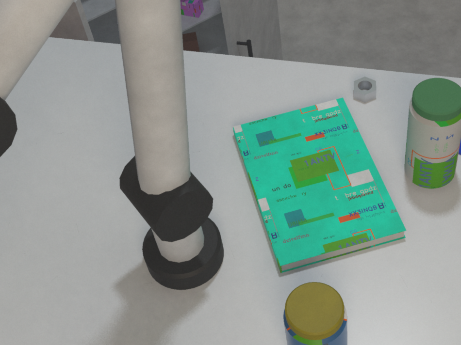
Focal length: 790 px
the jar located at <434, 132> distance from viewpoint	945 millimeters
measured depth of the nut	1134 millimeters
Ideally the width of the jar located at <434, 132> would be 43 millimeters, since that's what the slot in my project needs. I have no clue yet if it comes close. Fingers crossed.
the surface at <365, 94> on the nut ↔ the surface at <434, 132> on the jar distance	205 millimeters
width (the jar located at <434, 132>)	64 millimeters
